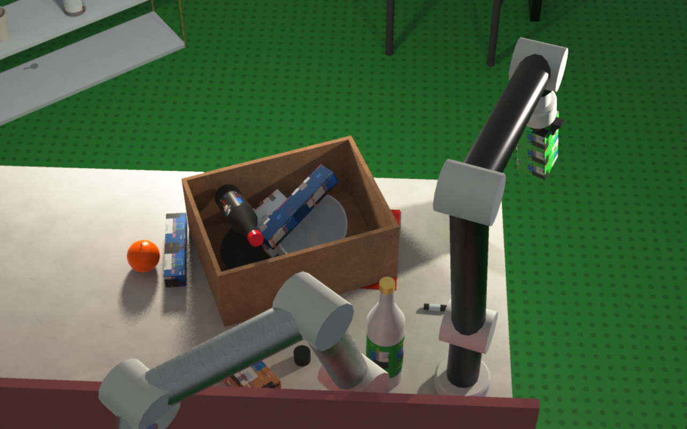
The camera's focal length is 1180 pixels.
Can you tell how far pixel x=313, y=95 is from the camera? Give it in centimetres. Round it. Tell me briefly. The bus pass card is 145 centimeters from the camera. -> Around 426 centimeters.
